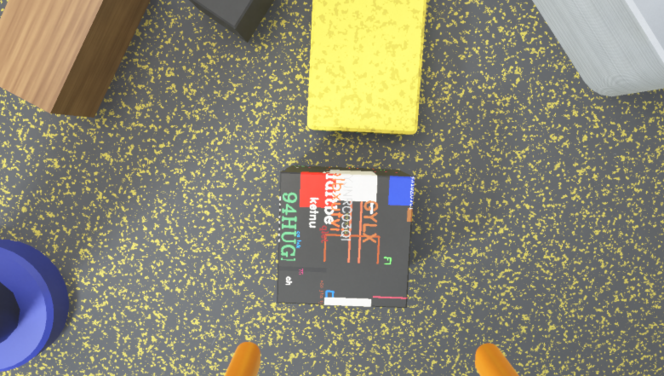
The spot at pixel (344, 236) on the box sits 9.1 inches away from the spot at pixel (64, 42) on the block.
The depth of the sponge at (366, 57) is 12.2 inches.
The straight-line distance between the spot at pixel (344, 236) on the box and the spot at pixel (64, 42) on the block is 9.1 inches.
